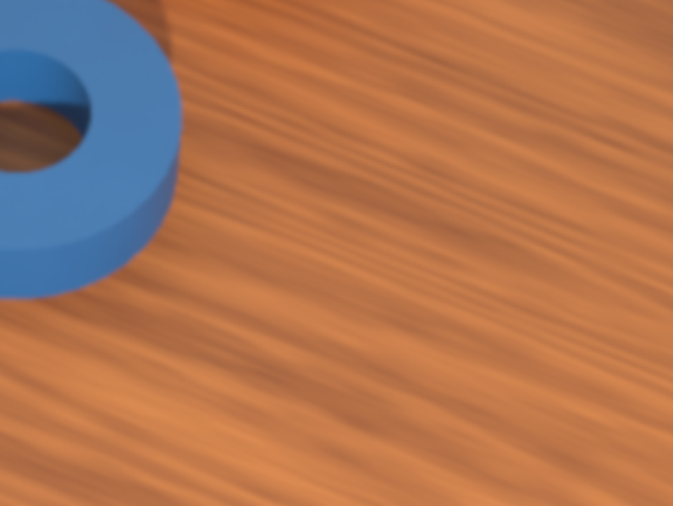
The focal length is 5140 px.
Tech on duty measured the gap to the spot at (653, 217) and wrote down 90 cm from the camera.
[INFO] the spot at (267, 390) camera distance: 87 cm
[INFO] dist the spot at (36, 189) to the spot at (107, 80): 3 cm
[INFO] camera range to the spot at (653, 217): 90 cm
